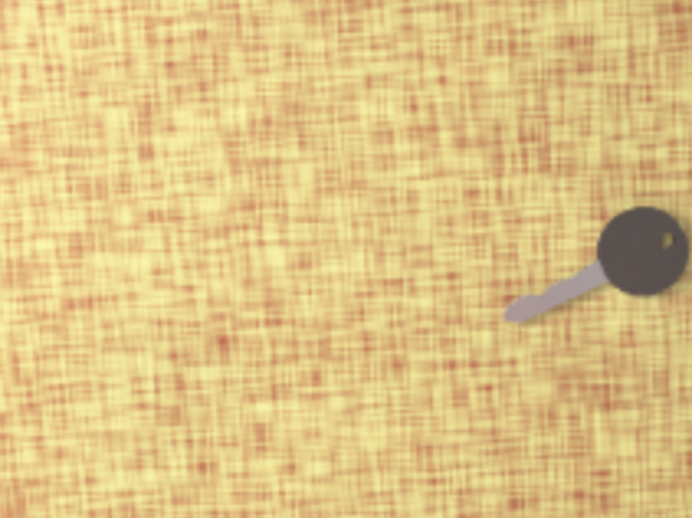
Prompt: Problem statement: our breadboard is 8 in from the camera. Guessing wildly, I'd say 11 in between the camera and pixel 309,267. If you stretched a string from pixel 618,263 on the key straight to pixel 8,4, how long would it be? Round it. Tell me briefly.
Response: They're about 7 in apart.

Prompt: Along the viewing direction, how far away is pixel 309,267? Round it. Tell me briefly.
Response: Roughly 15 in from the viewpoint.

